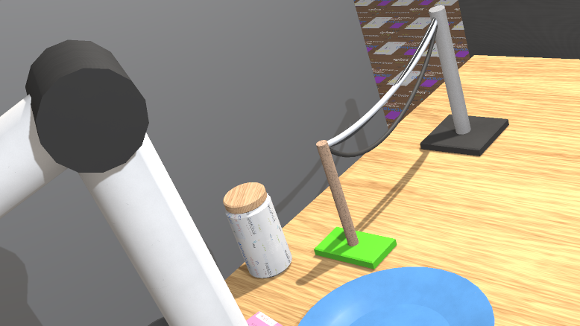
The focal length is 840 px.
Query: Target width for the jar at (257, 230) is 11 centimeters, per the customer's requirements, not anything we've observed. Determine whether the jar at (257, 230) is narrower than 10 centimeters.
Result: yes
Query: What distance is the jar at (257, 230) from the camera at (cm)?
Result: 125 centimeters from the camera.
